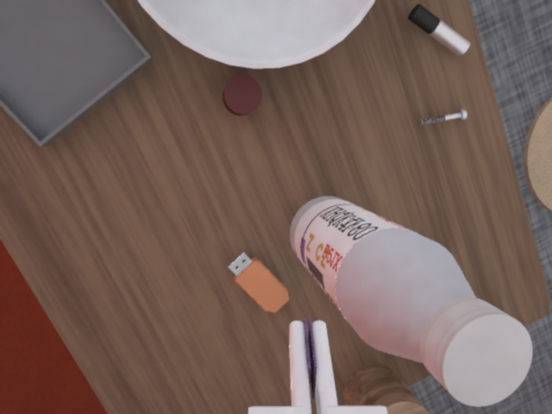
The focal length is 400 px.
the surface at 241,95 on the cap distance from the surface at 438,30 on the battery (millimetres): 136
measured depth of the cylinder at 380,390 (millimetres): 275
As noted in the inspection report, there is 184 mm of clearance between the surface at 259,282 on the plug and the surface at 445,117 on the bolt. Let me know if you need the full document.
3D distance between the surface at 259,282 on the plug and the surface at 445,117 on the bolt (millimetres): 184
